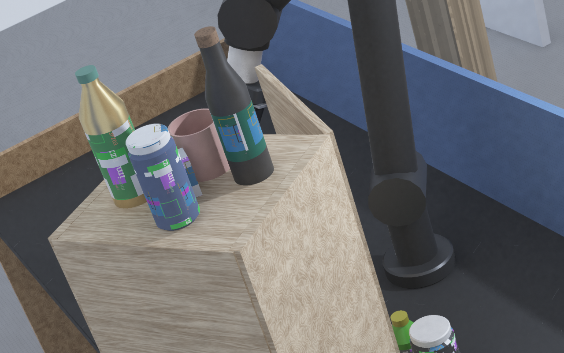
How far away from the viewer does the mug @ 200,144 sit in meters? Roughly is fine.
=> 1.8 m
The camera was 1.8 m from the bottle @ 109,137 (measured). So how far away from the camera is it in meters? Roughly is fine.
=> 1.8 m
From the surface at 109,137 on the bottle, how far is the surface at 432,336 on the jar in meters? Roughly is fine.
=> 0.7 m
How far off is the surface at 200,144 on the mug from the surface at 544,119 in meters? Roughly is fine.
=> 0.8 m
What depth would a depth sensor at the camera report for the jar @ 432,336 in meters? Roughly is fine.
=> 2.1 m
